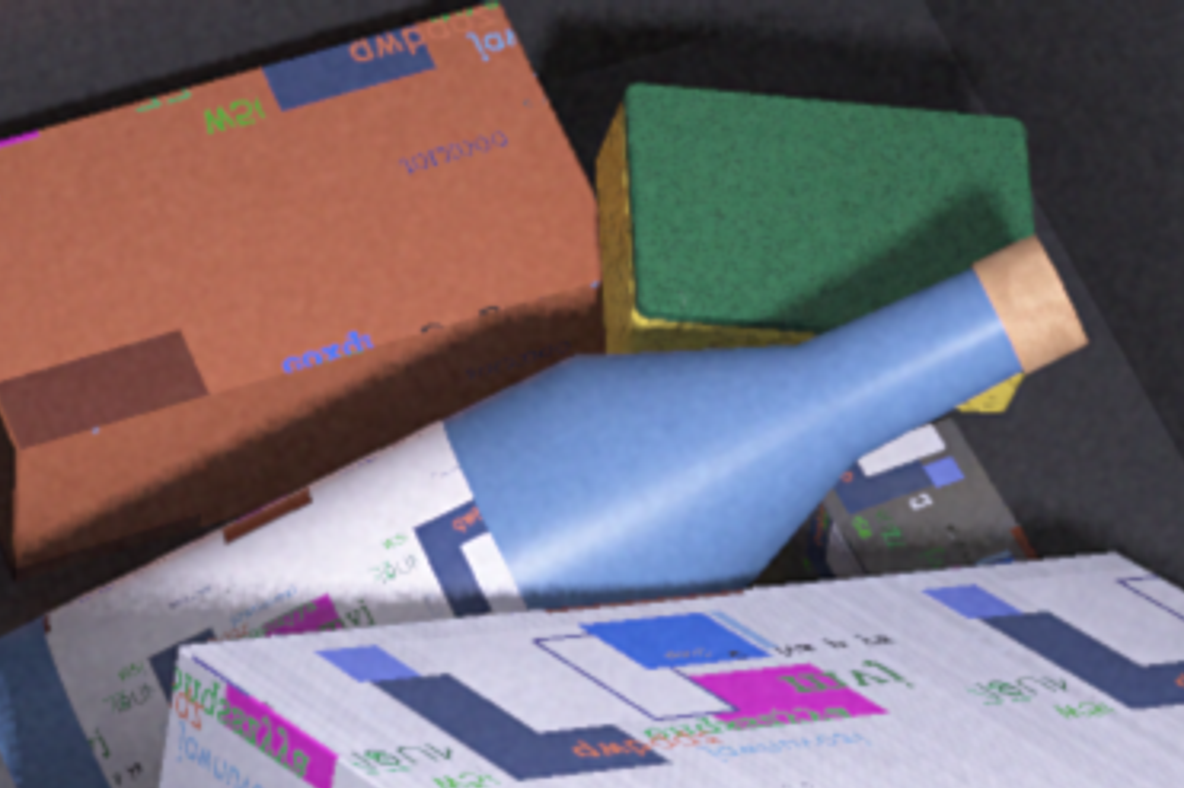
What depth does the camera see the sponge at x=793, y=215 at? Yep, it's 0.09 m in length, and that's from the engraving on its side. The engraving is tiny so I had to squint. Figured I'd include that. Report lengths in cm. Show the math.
Real size: about 9.0 cm (as stated)
Opposite edges: (601, 218), (1032, 218)
Size in the image = 1032 - 601 = 431 px
Focal length: about 7310 px
Distance from the camera = focal length * real size / size in the image = 7310 * 9.0 / 431 = 152.6 cm
